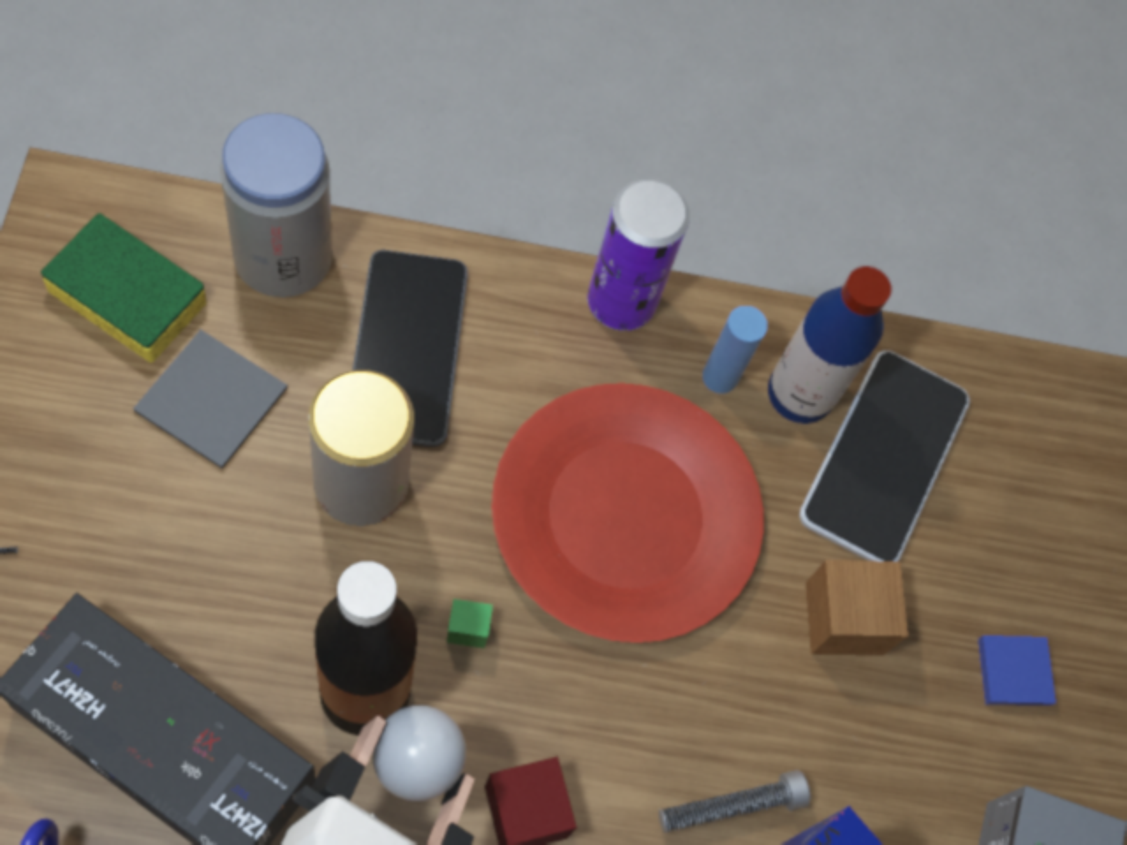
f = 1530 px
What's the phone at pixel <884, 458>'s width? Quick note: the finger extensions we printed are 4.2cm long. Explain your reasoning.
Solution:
Depth ≈ 112.0 cm
Opposite edges: (837, 435), (933, 482)
Apparent span = sqrt((933 - 837)^2 + (482 - 435)^2) = 107 px
Physical span = depth * apparent span / focal length = 112.0 * 107 / 1530 = 7.8 cm
